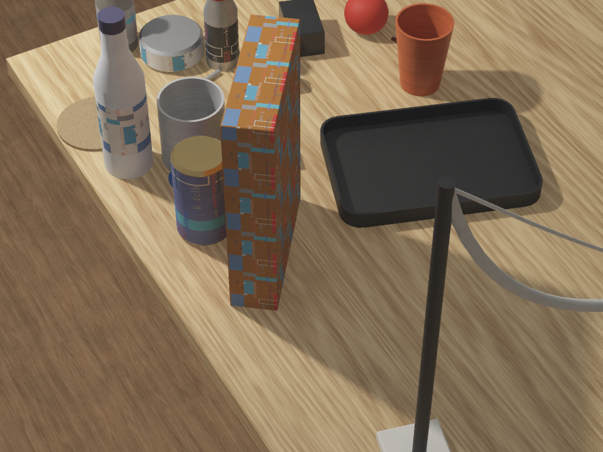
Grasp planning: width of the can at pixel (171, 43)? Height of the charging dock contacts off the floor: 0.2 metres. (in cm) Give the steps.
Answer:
Distance ~ 190.5 cm
Edges: (139, 43), (203, 43)
Apparent size = 203 - 139 = 64 px
Focal length ~ 1450 px
Actual size = distance * apparent size / focal length = 190.5 * 64 / 1450 = 8.4 cm
